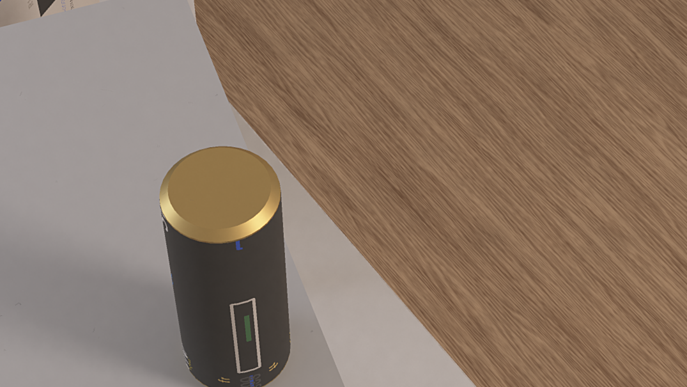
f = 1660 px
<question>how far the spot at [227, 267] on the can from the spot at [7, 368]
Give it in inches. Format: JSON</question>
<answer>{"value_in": 6.4}</answer>
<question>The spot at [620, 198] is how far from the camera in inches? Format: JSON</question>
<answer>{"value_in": 82.1}</answer>
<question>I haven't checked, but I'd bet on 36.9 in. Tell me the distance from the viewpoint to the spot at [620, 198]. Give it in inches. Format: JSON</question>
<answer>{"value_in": 82.1}</answer>
